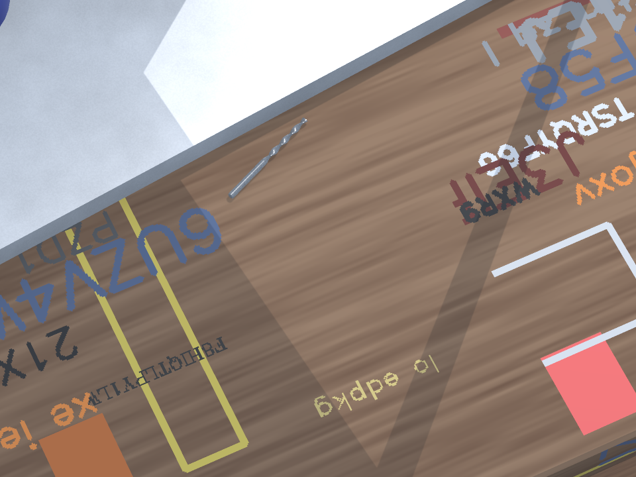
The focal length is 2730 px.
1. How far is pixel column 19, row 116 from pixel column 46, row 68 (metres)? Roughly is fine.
0.03
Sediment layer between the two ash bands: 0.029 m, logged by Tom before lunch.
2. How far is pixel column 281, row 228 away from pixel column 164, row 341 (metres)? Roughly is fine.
0.08
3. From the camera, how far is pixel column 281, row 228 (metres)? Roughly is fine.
1.24
